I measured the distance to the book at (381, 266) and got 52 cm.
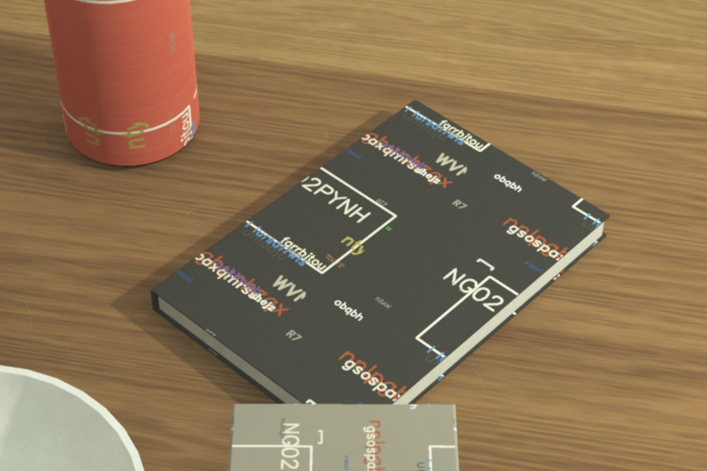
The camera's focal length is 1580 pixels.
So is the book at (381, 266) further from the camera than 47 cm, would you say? Yes.
